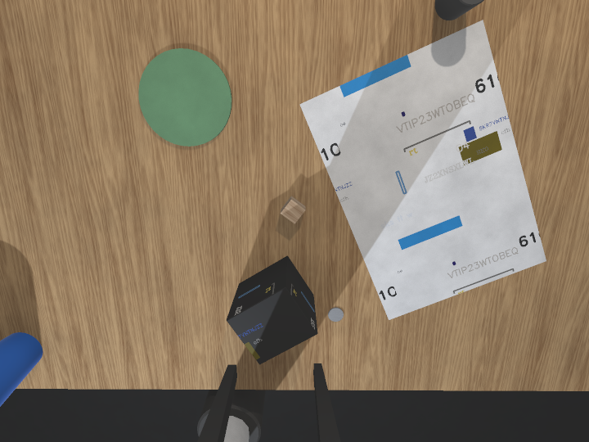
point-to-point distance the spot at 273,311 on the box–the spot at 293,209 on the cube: 11.6cm
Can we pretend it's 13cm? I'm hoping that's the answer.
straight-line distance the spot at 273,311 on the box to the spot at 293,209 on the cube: 11.6cm
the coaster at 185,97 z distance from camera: 38.9cm
